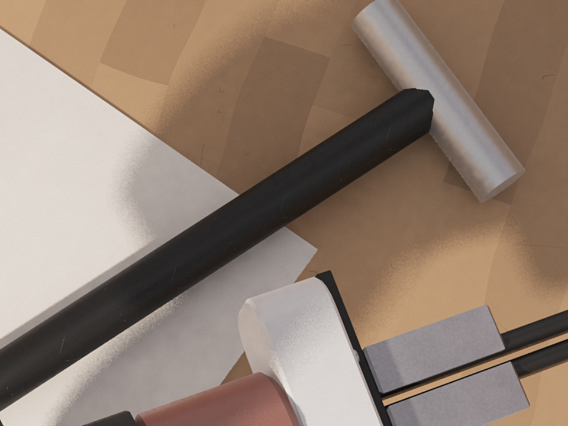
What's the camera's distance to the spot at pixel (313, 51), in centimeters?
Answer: The camera is 66.2 cm from the spot at pixel (313, 51).
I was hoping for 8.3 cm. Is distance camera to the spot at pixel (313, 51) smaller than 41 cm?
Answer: No
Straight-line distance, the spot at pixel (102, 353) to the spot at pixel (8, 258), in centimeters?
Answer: That's roughly 6.6 cm.
